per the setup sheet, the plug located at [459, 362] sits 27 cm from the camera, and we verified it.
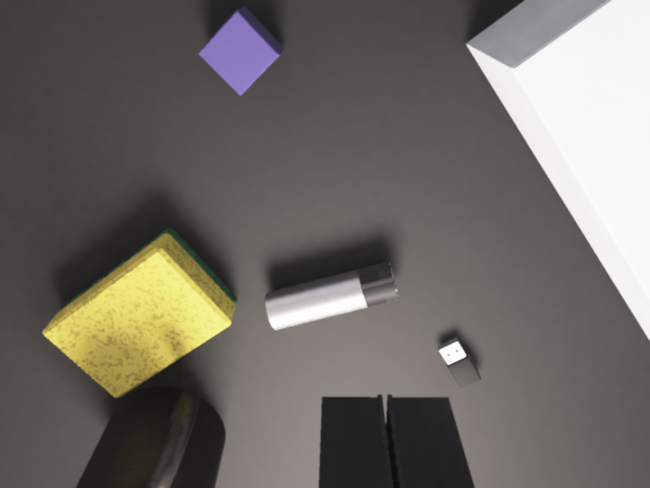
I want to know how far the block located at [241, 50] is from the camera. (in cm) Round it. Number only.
20
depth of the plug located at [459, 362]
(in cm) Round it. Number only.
27
